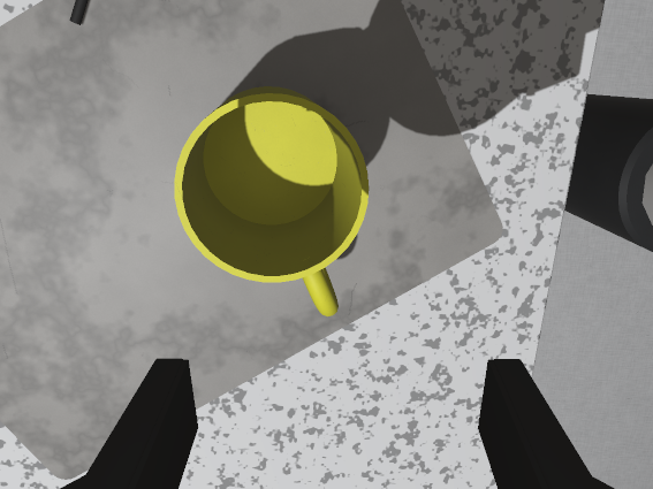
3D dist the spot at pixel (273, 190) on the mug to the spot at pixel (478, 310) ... 15.2 centimetres
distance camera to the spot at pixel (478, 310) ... 33.3 centimetres
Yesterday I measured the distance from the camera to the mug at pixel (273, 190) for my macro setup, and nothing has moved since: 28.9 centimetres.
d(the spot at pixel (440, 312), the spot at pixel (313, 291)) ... 12.4 centimetres
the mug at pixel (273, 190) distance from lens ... 28.9 centimetres
